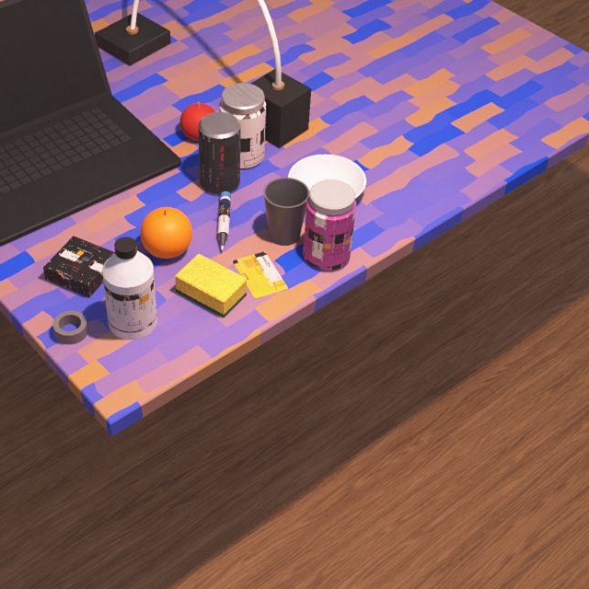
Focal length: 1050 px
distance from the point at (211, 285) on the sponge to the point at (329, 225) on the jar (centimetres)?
19
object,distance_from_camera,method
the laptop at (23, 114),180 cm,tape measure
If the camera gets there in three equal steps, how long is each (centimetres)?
60
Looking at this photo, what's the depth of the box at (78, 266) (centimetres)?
155
